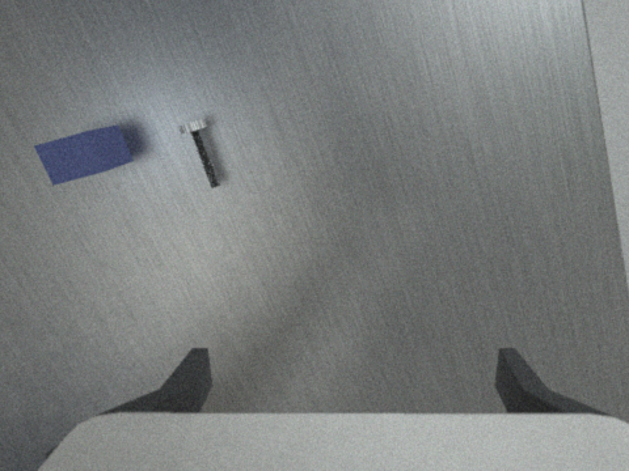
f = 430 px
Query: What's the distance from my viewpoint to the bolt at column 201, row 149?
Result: 25 cm.
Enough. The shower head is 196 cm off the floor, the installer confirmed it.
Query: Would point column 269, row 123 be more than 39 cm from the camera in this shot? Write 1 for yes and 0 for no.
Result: 0
